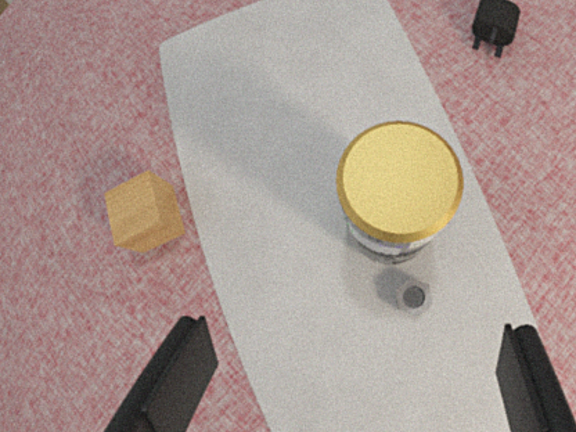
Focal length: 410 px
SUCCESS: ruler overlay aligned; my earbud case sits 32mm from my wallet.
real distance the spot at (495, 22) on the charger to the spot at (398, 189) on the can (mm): 228
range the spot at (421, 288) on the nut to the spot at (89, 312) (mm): 299
